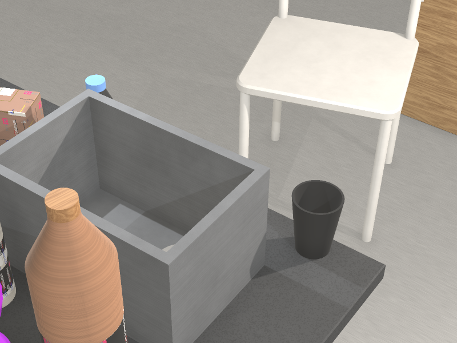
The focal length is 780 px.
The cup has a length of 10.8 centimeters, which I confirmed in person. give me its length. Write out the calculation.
True span ≈ 10.8 cm (your figure)
Answer: 10.8 cm
